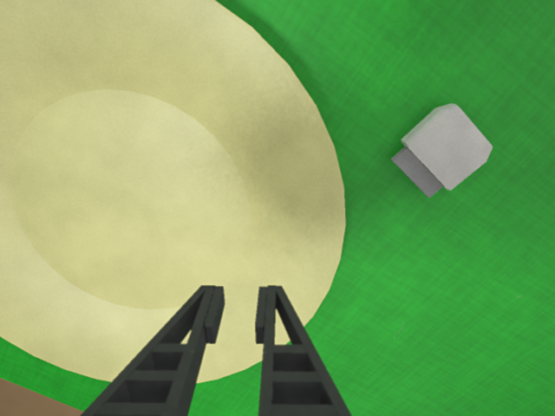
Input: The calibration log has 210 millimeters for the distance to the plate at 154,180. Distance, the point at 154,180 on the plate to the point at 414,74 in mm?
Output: 164 millimeters
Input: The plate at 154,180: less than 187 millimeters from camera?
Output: no
